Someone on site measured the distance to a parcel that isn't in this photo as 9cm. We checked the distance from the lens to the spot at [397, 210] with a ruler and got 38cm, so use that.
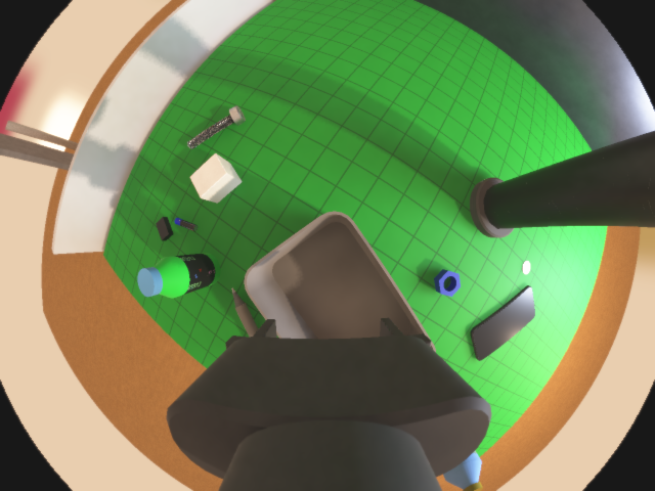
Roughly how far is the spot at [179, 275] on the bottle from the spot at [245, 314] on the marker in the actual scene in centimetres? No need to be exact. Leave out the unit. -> 15
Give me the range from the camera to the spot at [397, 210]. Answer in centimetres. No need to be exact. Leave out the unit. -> 38
